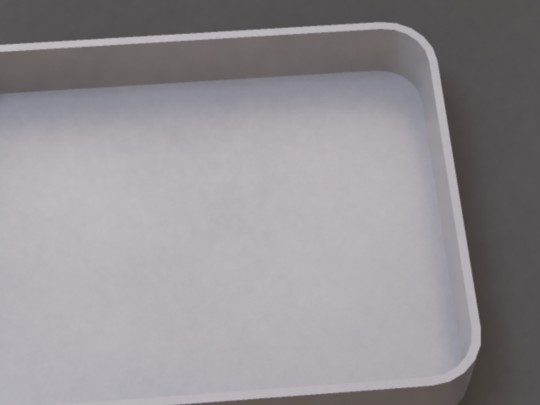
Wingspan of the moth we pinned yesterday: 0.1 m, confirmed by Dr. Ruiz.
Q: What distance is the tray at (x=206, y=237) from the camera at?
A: about 0.403 m
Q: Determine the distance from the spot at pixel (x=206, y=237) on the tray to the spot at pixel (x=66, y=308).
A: about 0.041 m
